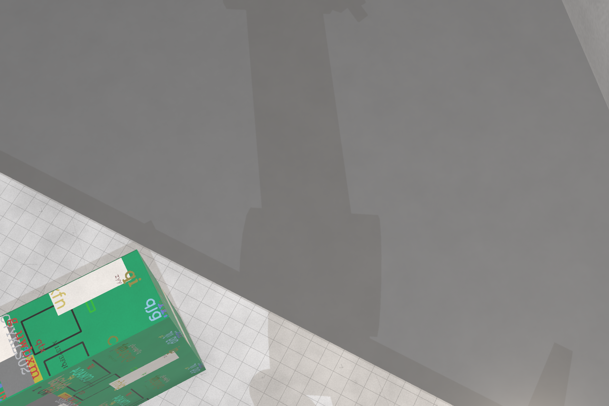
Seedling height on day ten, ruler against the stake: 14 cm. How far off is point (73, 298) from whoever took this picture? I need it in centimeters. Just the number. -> 54.2
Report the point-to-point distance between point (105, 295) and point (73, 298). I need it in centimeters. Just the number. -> 2.1
